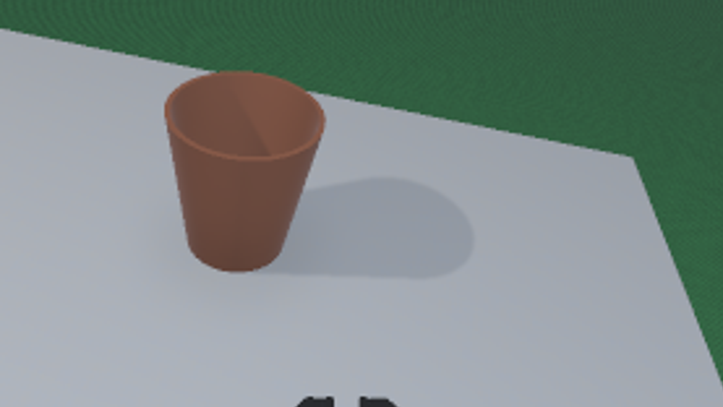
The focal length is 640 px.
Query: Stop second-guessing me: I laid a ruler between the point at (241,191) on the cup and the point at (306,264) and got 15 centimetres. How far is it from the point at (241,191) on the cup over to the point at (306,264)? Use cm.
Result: 15 cm.
